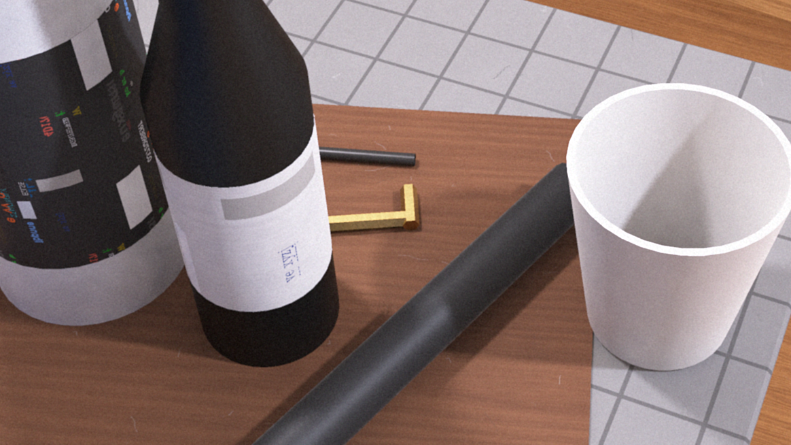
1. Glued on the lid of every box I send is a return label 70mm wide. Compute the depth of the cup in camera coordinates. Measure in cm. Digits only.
57.2
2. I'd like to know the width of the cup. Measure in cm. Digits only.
8.1
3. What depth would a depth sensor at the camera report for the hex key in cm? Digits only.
60.6
